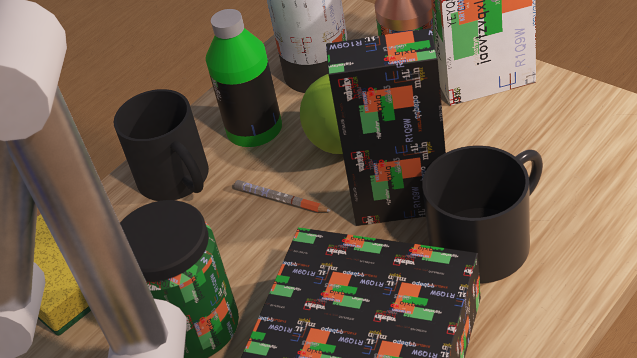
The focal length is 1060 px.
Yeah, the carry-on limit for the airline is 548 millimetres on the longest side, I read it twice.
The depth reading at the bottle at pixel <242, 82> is 1027 millimetres.
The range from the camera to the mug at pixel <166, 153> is 1005 millimetres.
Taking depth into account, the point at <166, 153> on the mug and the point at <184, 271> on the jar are 204 millimetres apart.
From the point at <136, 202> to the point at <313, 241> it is 238 millimetres.
